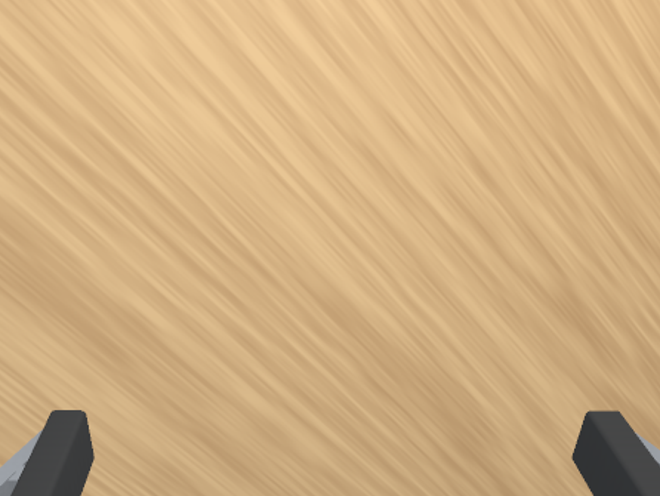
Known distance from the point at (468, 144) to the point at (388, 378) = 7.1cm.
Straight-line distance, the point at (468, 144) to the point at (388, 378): 7.1cm.
